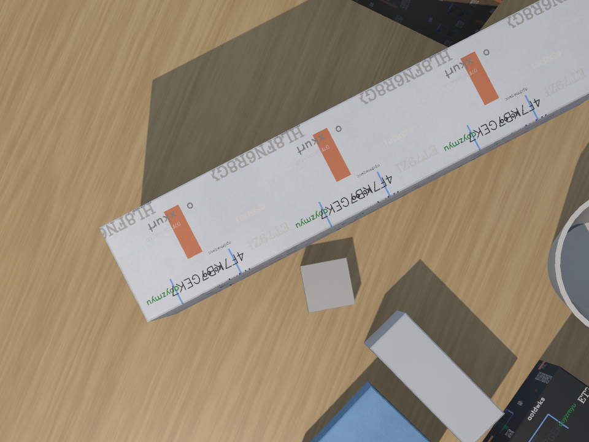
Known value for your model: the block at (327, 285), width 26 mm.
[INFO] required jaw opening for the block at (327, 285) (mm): 26
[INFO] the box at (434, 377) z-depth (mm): 746
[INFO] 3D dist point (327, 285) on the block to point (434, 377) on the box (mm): 82
